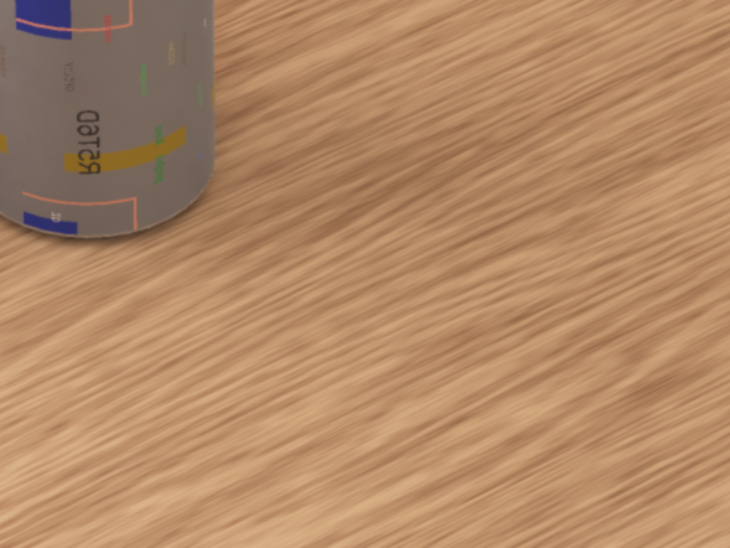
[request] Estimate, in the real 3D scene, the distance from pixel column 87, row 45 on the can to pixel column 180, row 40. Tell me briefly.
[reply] Looks like 0.03 m.
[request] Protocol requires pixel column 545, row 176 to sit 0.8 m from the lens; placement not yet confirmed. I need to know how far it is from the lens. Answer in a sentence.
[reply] I'd estimate 1.56 m.
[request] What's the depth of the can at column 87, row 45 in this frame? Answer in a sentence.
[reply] The camera is 1.49 m from the can at column 87, row 45.
